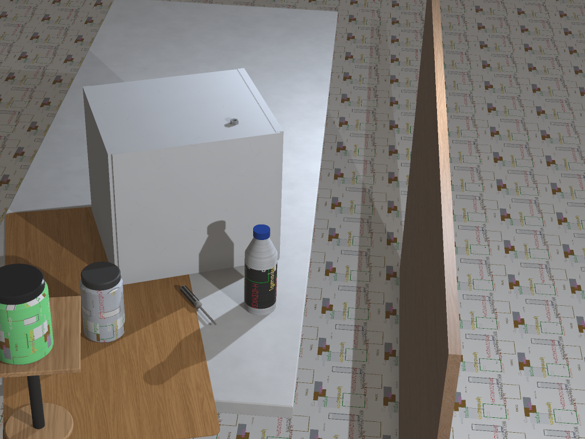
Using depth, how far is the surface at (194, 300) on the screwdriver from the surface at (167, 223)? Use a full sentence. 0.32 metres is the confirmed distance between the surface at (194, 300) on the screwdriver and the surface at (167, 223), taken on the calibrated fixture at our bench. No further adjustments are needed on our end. The direct distance between the surface at (194, 300) on the screwdriver and the surface at (167, 223) works out to 0.32 metres.
